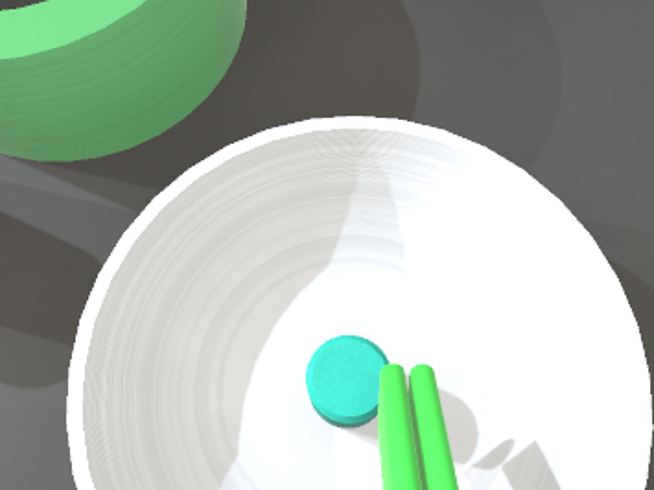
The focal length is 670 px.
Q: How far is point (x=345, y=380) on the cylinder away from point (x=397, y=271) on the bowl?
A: 0.039 m
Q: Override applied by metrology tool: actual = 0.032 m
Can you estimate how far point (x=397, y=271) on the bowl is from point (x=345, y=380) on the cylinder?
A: 0.032 m
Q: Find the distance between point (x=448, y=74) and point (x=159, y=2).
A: 0.07 m
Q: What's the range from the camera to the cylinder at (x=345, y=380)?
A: 0.116 m
